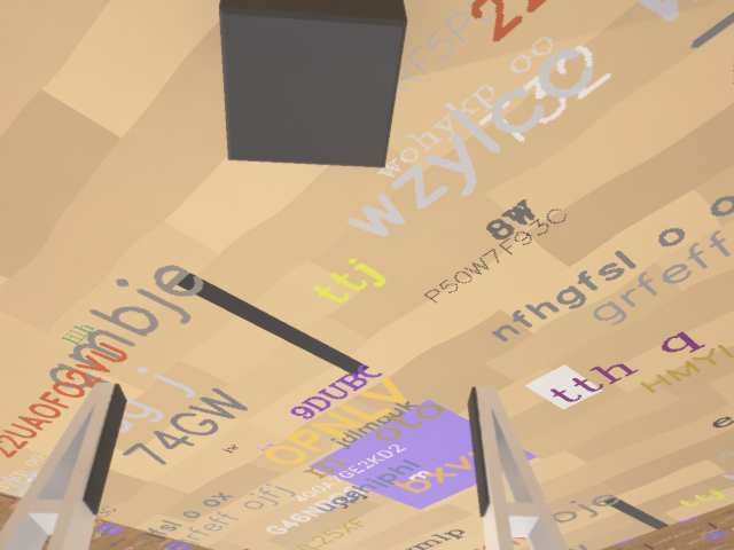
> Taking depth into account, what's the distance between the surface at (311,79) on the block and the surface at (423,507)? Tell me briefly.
That's roughly 39.2 cm.
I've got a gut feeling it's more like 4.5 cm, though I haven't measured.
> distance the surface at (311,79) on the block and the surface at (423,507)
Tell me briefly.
Roughly 39.2 cm.
